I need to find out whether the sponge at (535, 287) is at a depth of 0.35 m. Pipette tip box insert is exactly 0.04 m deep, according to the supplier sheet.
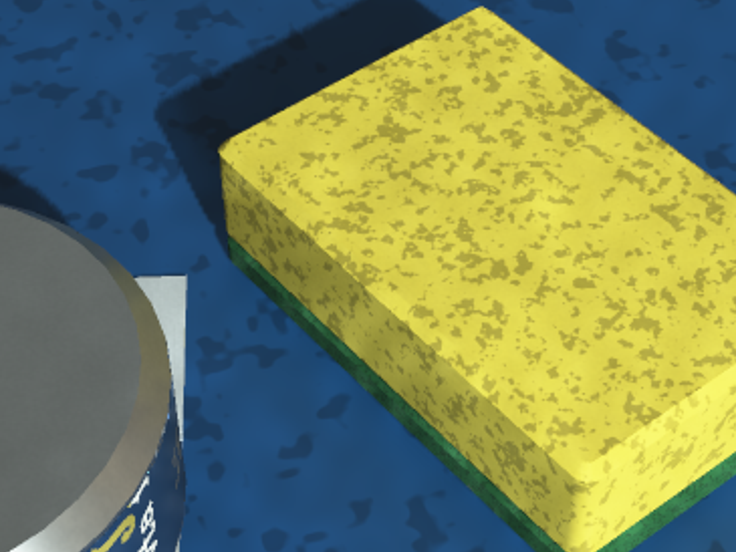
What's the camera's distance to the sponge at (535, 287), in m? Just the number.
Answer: 0.31
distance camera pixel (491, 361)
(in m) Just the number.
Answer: 0.3
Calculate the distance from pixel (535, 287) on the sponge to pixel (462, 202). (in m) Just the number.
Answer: 0.02
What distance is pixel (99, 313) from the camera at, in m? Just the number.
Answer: 0.3
